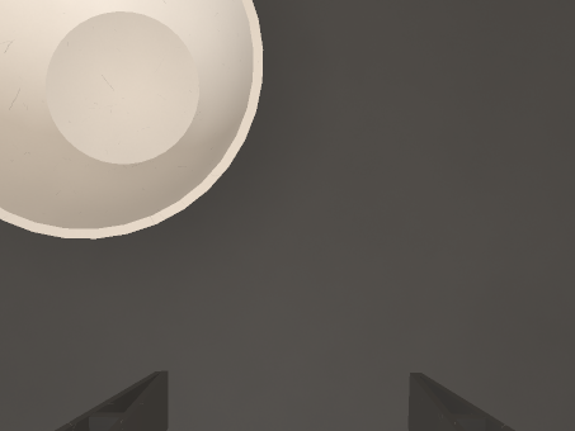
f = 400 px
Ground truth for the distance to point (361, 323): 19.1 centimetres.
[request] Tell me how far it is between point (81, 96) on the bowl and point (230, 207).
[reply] 8.3 centimetres.
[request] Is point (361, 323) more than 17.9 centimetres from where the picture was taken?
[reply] Yes.
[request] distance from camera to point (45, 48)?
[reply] 18.2 centimetres.
